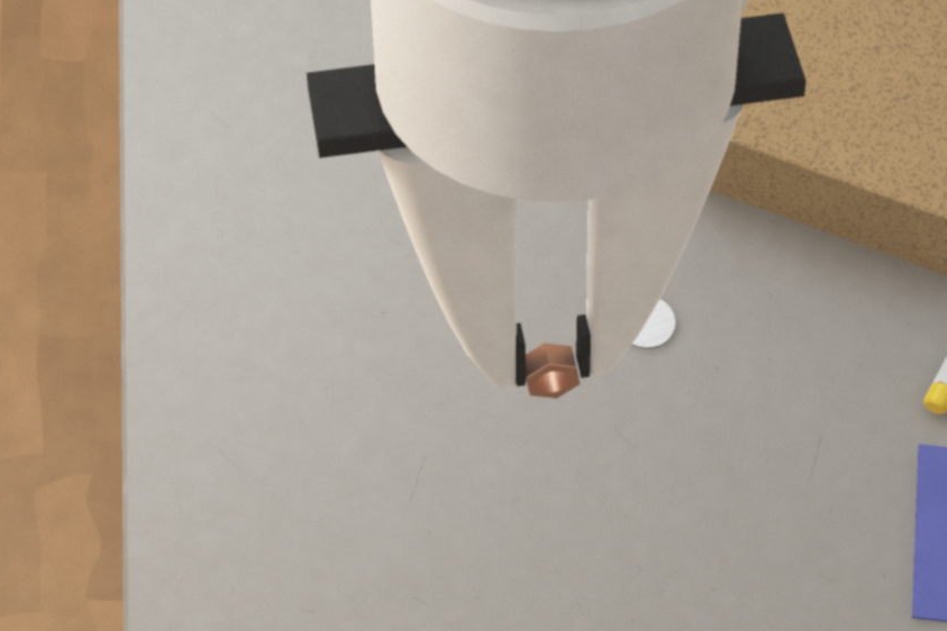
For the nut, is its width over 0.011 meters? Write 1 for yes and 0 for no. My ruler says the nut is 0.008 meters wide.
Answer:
0
